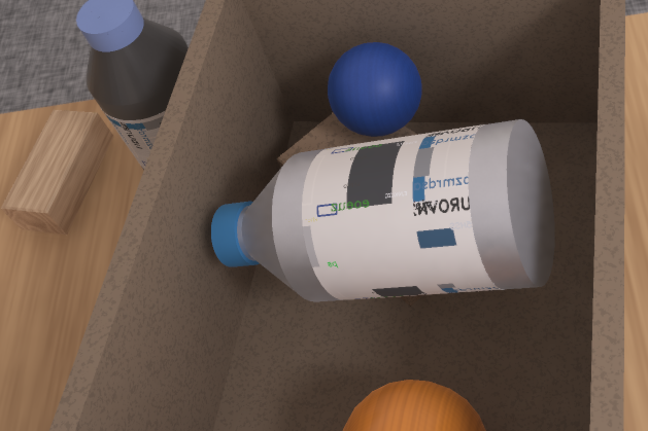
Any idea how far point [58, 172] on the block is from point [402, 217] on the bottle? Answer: Around 26.5 cm.
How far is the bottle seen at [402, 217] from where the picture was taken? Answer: Around 34.3 cm.
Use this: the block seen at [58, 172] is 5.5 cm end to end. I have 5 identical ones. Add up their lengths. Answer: 27.5 cm.
